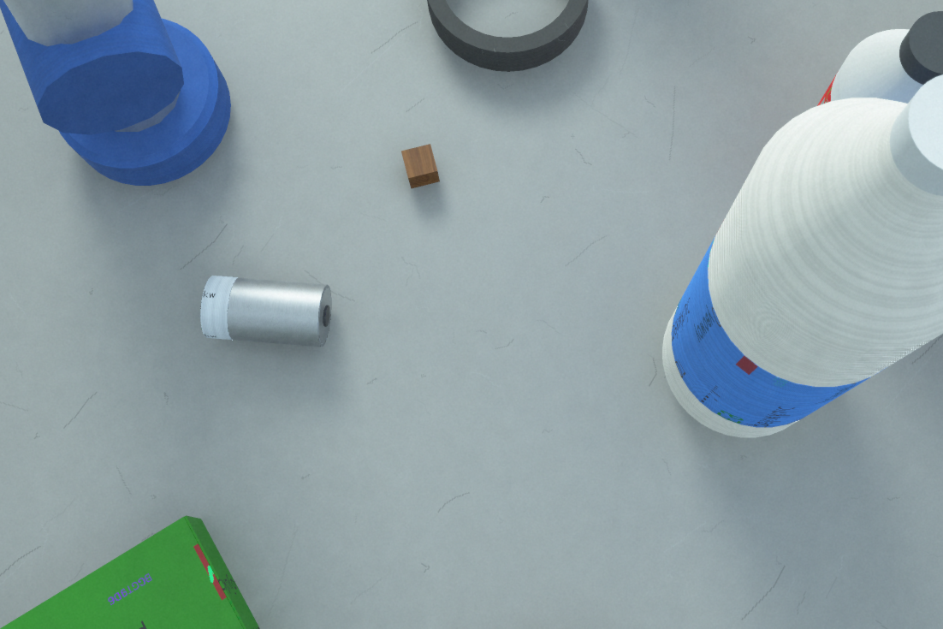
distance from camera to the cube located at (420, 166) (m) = 0.605
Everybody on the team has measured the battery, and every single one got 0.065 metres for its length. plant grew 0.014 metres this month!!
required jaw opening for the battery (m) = 0.032
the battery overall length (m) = 0.065
